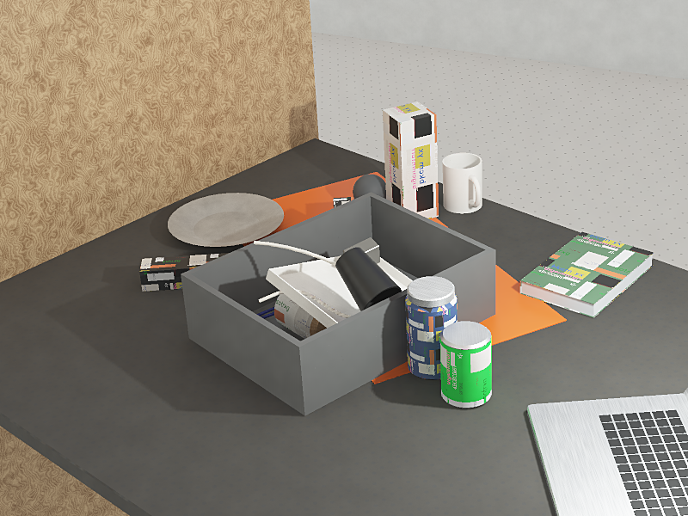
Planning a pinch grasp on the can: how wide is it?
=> 0.07 meters.
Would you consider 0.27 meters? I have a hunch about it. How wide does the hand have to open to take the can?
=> 0.07 meters.
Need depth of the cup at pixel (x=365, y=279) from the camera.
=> 2.01 meters.
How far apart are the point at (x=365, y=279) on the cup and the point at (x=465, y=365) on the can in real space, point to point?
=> 0.21 meters.
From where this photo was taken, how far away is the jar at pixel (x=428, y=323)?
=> 1.98 meters.
